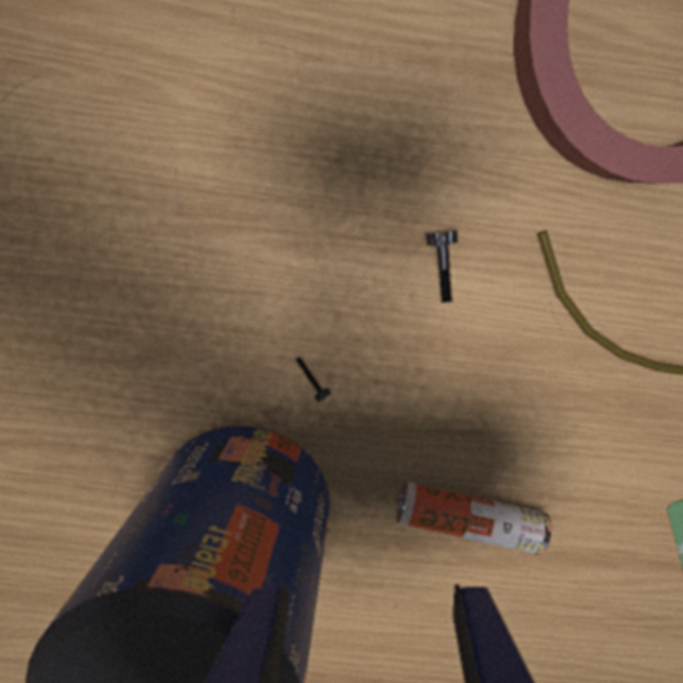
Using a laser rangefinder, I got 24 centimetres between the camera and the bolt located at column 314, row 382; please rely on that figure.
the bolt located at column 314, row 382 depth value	24 centimetres.
